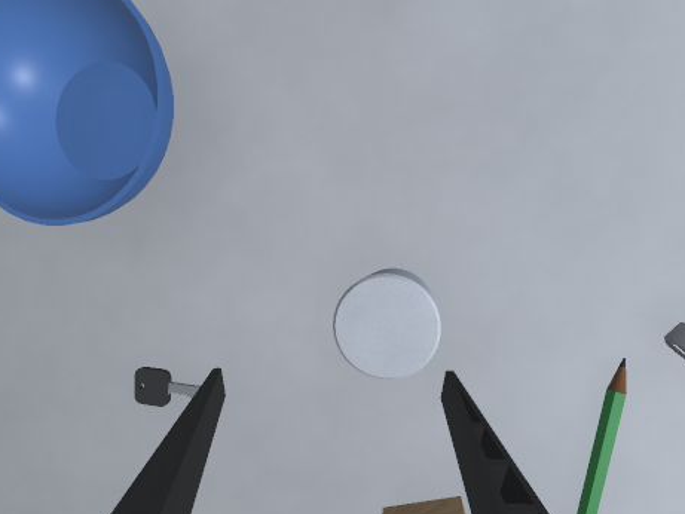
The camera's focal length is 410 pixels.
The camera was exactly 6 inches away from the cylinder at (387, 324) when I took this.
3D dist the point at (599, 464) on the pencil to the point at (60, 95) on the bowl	13 inches
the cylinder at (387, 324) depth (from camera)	6 inches
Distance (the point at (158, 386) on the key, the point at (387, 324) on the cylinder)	6 inches
